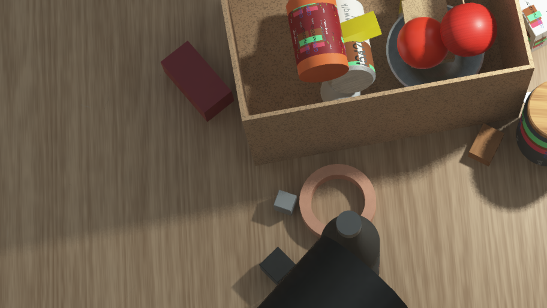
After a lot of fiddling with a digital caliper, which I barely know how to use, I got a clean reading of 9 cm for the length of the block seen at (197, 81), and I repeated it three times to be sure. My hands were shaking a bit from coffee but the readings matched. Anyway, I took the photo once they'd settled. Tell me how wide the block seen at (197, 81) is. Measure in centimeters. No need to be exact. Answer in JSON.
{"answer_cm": 5}

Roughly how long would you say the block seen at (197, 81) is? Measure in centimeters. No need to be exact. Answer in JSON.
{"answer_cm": 9}

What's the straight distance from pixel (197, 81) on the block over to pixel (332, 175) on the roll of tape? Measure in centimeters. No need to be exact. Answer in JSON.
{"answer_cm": 20}

